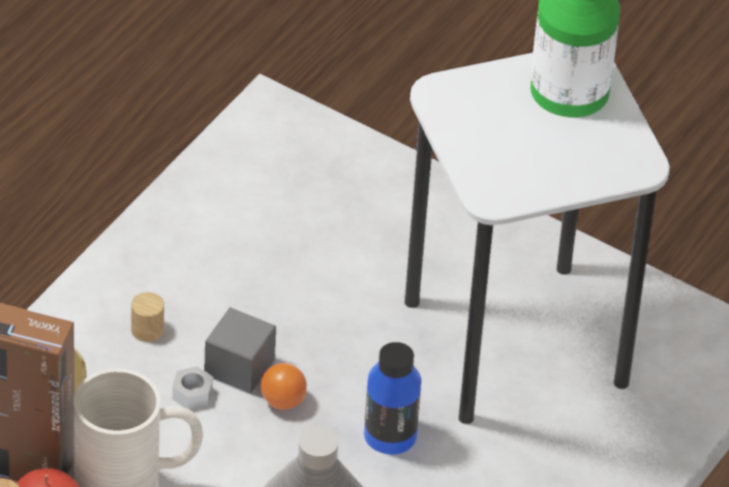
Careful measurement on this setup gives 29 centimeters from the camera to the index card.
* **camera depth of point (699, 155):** 467 centimeters
